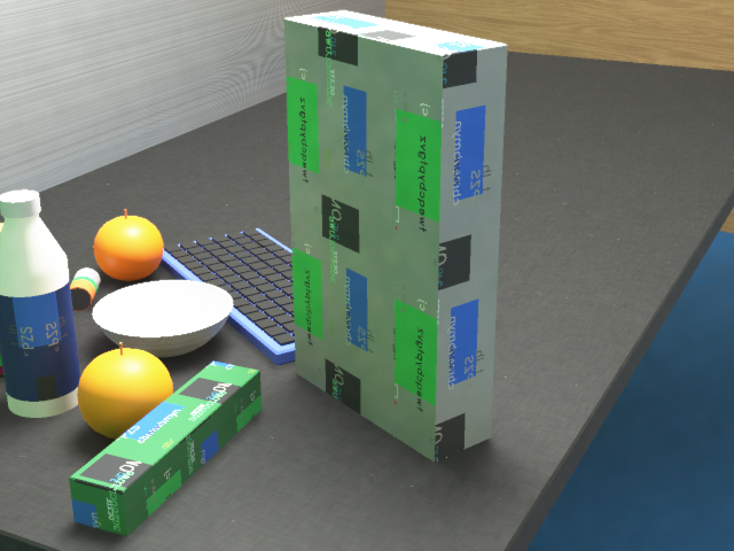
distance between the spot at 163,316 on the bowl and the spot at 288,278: 5.5 inches
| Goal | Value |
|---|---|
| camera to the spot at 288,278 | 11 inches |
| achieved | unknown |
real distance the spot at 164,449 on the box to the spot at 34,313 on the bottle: 6.7 inches
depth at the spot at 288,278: 44.5 inches
